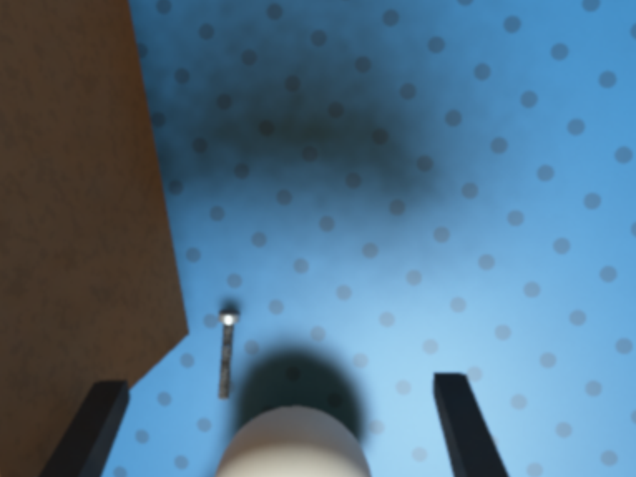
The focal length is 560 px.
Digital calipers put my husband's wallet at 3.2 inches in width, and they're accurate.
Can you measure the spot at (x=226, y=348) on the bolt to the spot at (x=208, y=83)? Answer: approx. 3.5 inches
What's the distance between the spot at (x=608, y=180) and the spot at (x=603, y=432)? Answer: approx. 3.3 inches
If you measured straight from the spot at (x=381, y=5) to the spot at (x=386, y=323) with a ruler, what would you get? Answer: approx. 4.1 inches
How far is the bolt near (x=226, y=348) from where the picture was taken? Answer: approx. 7.6 inches
